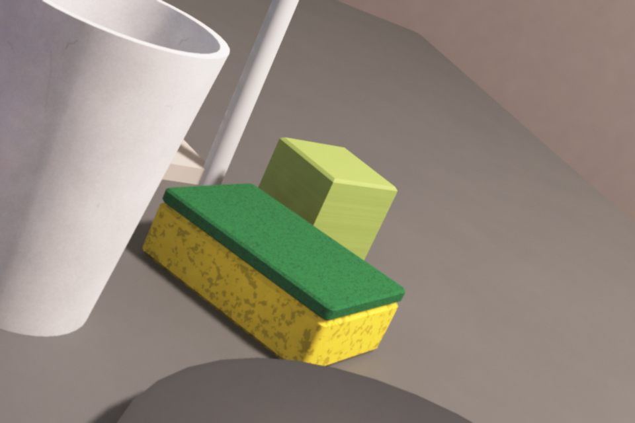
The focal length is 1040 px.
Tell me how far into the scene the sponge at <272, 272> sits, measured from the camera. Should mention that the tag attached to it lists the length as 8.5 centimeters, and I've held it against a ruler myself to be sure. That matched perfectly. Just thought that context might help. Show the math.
Actual span ≈ 8.5 cm, as given
Edge pixels: (164, 201), (376, 347)
Span in the image = √((376 − 164)² + (347 − 201)²) = 257 px
Depth = focal length × actual span / span in the image = 1040 × 8.5 / 257 = 34.4 cm
